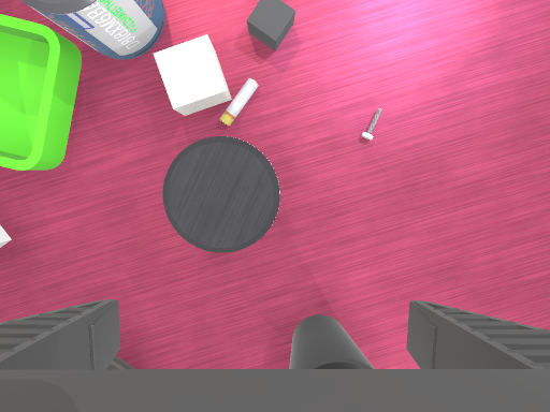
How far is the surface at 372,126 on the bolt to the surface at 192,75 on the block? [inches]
6 in

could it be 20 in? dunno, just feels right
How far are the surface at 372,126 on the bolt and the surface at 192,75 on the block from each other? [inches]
6 in

